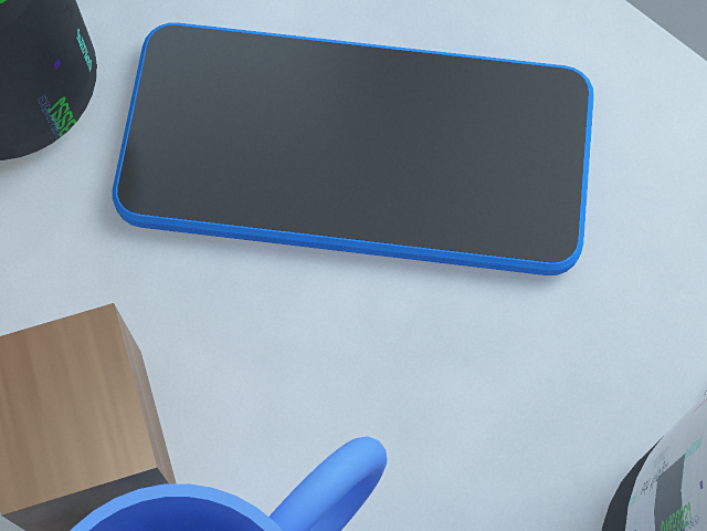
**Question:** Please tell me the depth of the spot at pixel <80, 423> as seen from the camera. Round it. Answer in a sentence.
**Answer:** The depth is 13 inches.

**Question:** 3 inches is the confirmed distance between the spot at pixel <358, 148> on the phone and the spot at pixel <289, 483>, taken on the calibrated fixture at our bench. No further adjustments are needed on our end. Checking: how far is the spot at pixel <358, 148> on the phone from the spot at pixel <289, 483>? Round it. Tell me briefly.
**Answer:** From what you told me, 3 inches.

